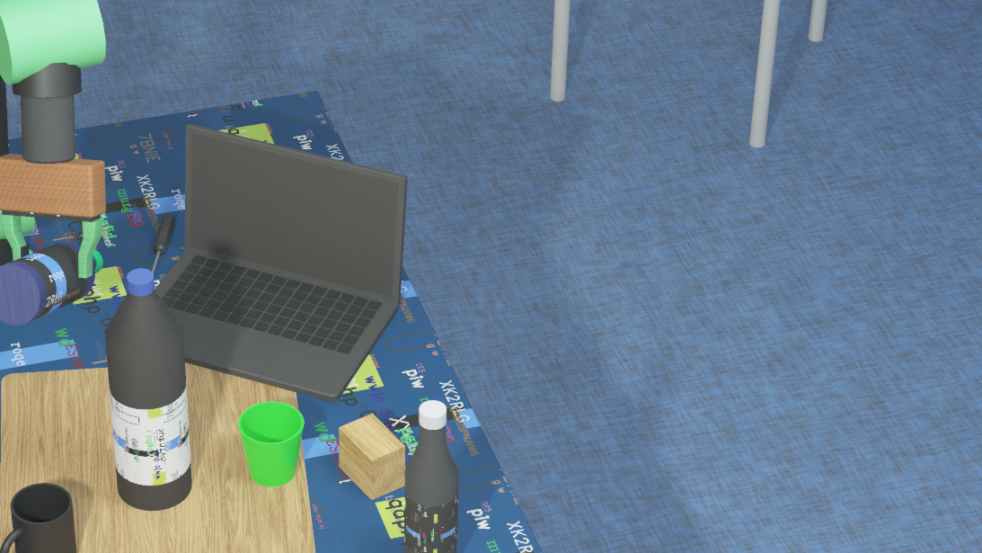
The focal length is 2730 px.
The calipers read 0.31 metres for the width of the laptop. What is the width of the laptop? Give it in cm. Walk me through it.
Real span ≈ 31.0 cm, as given
Answer: 31.0 cm
